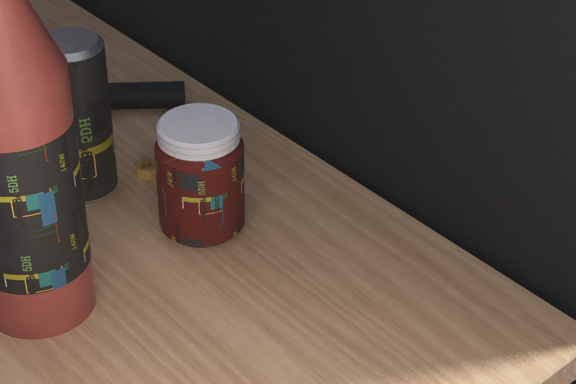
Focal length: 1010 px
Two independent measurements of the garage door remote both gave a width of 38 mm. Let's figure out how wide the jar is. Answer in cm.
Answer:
6.4 cm
